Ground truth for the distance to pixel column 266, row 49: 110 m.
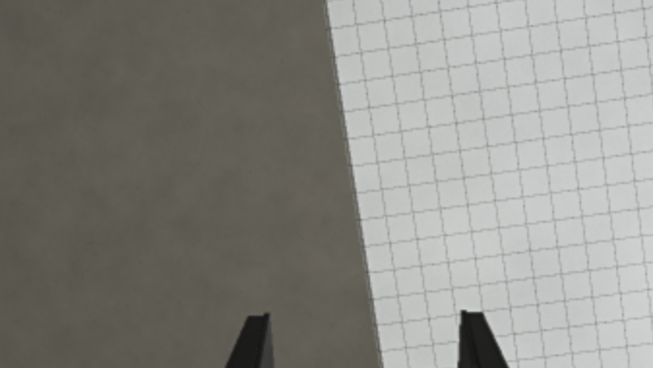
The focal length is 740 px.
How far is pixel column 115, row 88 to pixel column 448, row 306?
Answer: 90.8 centimeters
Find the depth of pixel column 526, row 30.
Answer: 26.6 centimeters
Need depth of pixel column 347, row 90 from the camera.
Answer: 27.7 centimeters
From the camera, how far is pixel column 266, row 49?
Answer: It looks closer to 106.3 centimeters, so I'd double-check that 110 m.
